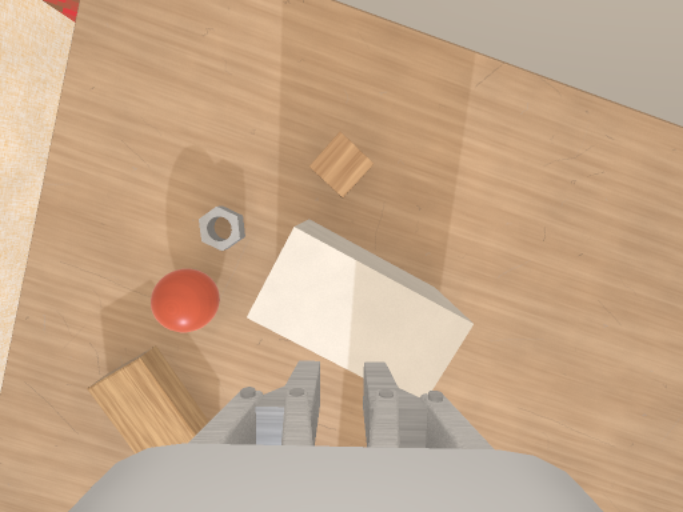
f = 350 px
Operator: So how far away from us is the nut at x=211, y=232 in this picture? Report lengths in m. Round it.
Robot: Maybe 0.24 meters.
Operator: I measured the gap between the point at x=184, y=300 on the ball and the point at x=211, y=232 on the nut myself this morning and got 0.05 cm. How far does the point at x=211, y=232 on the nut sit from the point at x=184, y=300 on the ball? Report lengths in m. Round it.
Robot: That 0.05 cm doesn't fit this picture. I'd estimate 0.05 meters.
